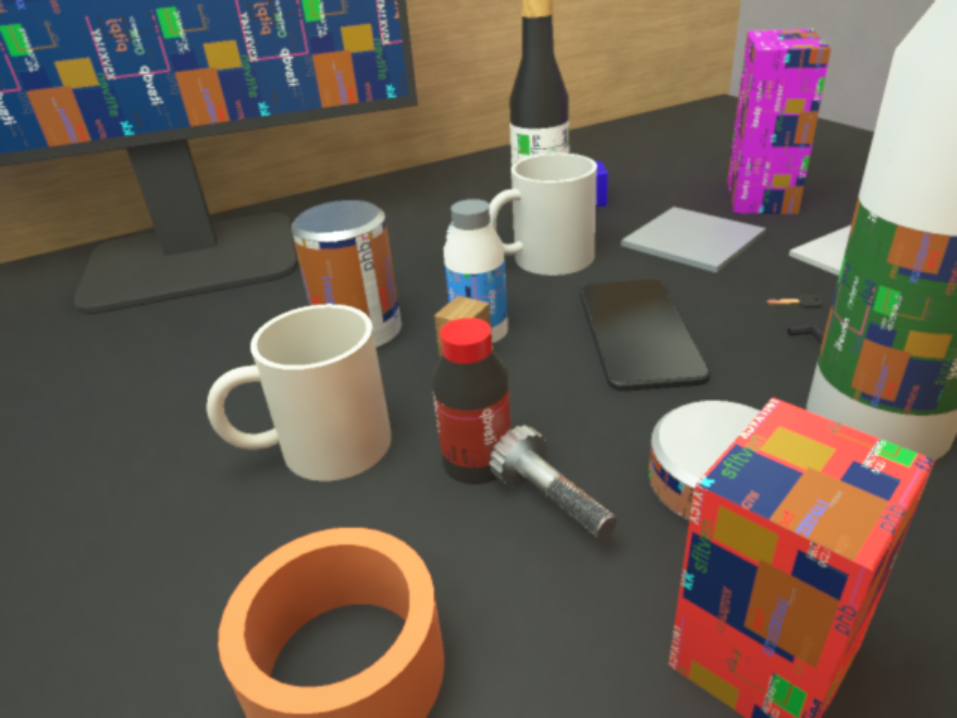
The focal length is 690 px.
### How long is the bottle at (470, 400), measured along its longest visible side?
0.108 m

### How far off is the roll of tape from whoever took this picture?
0.366 m

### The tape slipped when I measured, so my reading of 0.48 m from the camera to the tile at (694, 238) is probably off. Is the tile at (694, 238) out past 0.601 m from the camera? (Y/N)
Y

